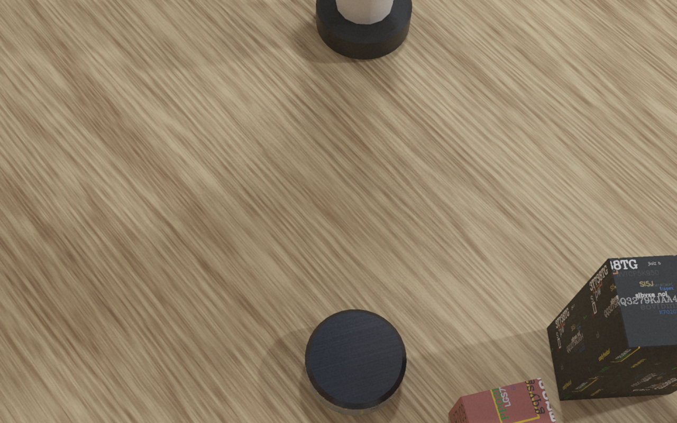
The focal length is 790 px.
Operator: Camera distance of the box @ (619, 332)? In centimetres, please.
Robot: 53.5 cm or so.
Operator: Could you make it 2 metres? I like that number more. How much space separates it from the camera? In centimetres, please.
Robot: About 53.5 cm.
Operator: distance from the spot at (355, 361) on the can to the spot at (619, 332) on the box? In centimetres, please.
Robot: Looks like 21.6 cm.
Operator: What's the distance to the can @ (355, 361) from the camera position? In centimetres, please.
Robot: Maybe 65 cm.
